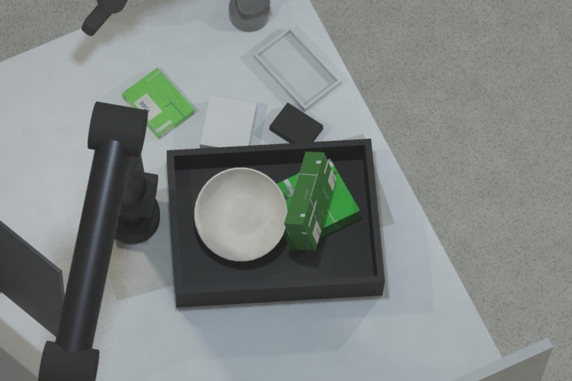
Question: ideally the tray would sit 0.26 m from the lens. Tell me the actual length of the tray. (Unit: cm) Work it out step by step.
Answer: Distance ≈ 555.3 cm
Opposite edges: (271, 40), (323, 97)
Apparent span = √((323 − 271)² + (97 − 40)²) = 77 px
Focal length ≈ 2780 px
Actual span = distance × apparent span ÷ focal length = 555.3 × 77 ÷ 2780 = 15.4 cm
